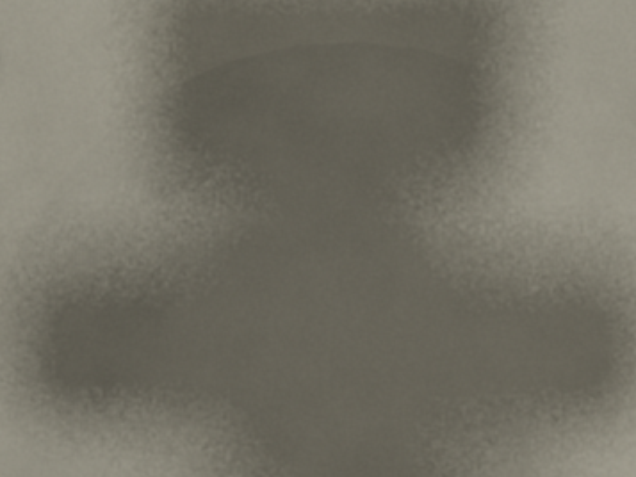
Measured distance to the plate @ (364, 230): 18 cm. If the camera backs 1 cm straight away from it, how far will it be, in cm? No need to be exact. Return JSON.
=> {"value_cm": 19}
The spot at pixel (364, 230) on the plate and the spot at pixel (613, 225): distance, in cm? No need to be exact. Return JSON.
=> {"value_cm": 5}
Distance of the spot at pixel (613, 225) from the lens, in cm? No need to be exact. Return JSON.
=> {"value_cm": 18}
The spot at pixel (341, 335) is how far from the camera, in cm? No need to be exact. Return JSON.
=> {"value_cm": 18}
